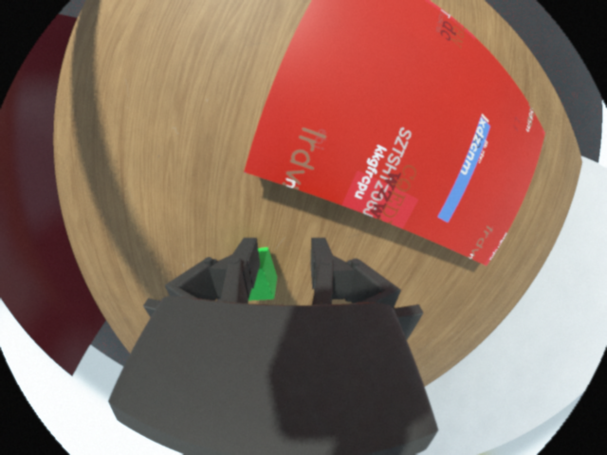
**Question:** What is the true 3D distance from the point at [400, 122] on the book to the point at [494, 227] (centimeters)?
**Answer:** 14 cm

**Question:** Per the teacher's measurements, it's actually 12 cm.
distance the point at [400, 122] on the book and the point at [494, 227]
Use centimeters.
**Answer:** 12 cm

